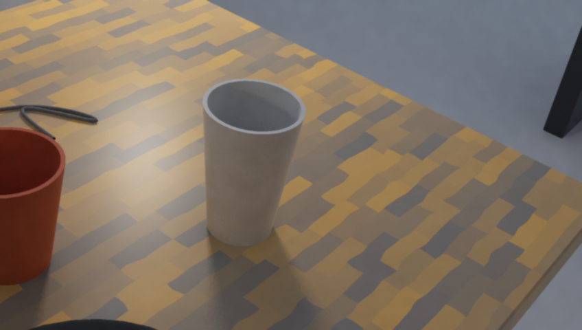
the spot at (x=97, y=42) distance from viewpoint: 32.9 inches.
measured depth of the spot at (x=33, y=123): 27.5 inches.
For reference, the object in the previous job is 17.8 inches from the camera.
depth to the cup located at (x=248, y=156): 21.8 inches.
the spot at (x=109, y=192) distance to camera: 25.3 inches.
